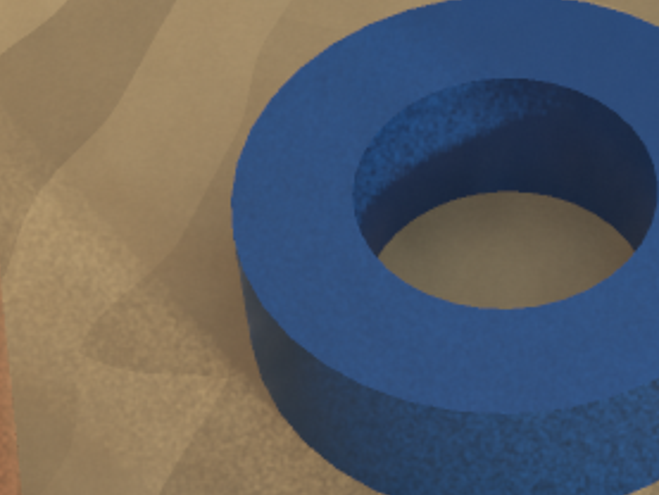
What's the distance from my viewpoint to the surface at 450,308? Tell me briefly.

9.1in.

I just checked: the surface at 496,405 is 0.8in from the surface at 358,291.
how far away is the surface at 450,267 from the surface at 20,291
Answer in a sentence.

I get 2in.

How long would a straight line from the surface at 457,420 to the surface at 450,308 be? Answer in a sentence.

I get 0.5in.

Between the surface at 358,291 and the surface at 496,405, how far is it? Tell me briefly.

Using the given value, 0.8in.

